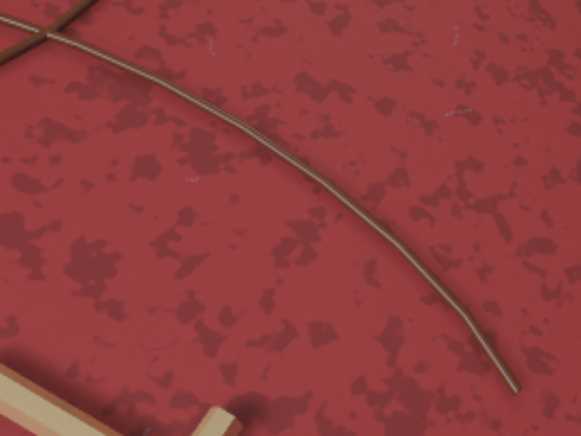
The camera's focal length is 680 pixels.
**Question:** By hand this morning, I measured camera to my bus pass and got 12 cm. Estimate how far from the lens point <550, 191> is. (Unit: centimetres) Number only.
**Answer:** 22

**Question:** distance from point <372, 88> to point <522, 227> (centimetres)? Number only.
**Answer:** 7

